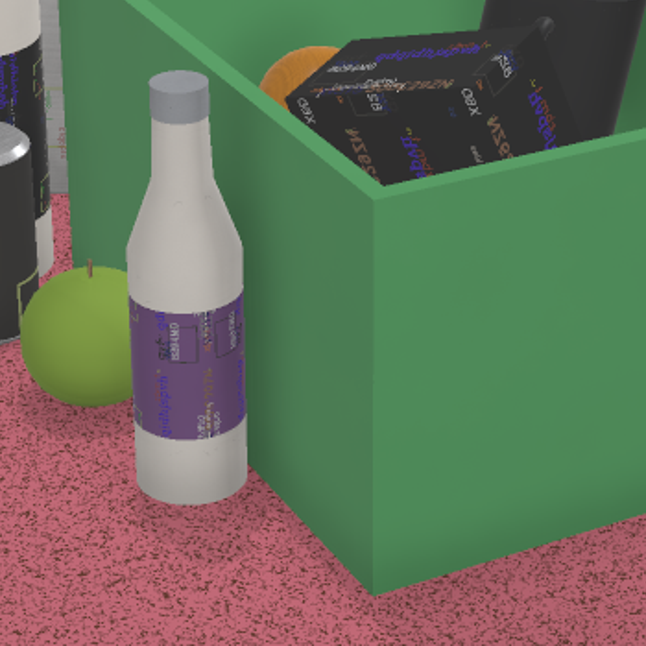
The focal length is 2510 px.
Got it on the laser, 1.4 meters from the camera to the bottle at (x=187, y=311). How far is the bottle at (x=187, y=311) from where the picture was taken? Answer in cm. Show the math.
Distance ≈ 140.0 cm (your figure)
So the depth is 140.0 cm.
